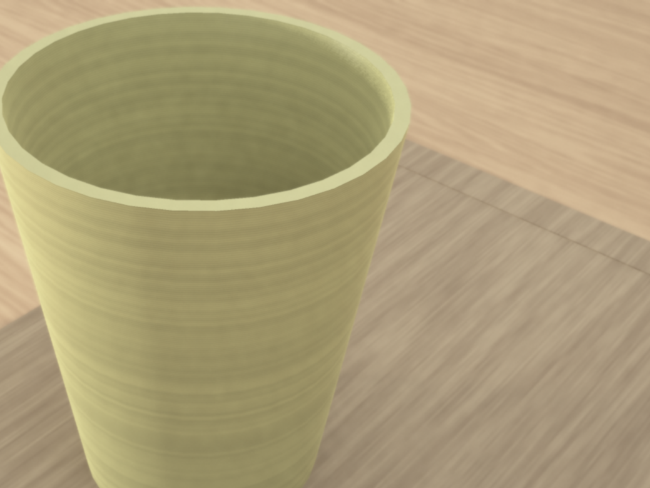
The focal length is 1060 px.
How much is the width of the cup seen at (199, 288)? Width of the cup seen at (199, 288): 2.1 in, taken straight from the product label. 2.1 in.
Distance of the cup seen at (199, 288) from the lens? 5.4 in.
